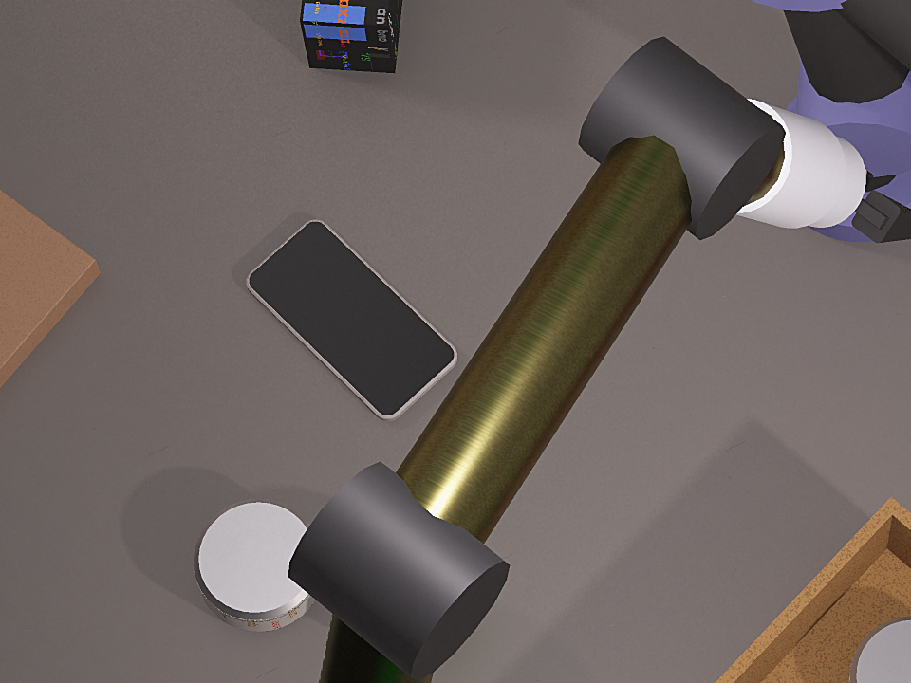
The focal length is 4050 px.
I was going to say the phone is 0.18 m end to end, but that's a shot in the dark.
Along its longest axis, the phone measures 0.15 m.
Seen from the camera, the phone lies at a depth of 2.79 m.
